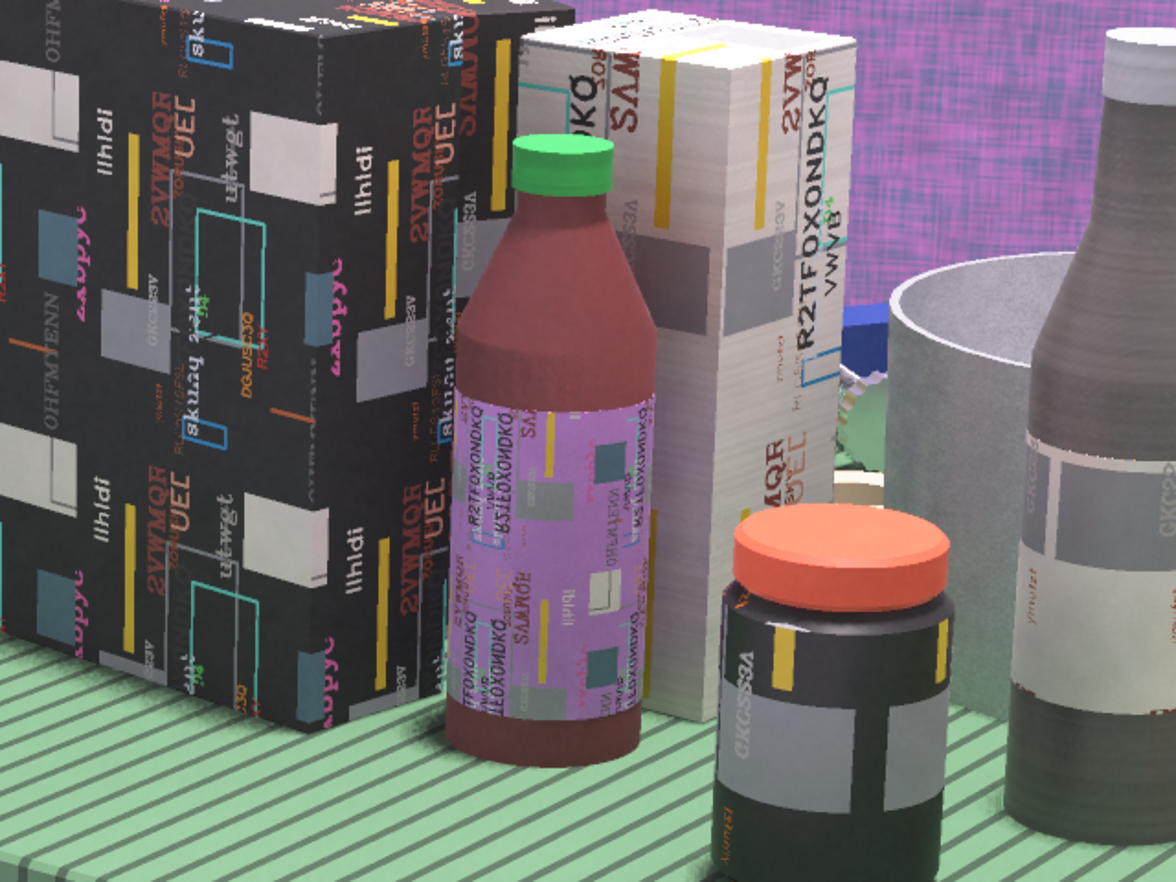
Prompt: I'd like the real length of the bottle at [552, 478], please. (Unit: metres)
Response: 0.19

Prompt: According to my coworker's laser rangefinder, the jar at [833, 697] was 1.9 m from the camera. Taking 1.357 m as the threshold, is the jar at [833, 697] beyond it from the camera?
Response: yes

